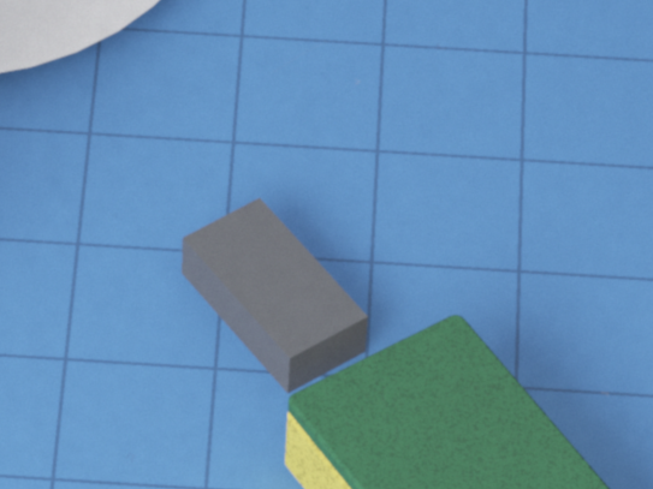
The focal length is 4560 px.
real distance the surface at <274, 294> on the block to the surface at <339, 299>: 2 cm.
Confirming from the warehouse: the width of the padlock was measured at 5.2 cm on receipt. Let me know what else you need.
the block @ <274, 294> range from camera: 141 cm.
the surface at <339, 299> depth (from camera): 141 cm.
